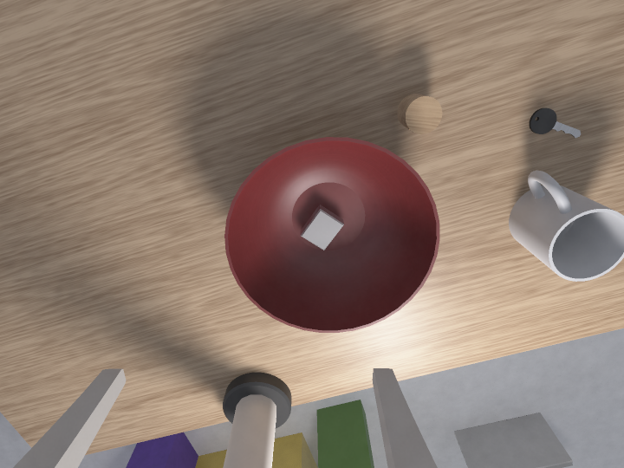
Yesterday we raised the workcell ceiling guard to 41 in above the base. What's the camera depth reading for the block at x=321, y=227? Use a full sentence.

The z-distance from the camera to the block at x=321, y=227 is 16 in.

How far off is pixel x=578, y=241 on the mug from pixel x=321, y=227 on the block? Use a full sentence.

In the real scene, pixel x=321, y=227 on the block and pixel x=578, y=241 on the mug are separated by 11 in, point to point.

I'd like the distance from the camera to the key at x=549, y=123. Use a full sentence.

The distance between the lens and the key at x=549, y=123 is 15 in.

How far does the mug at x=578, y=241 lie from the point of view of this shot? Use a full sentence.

The mug at x=578, y=241 has a depth from the camera of 16 in.

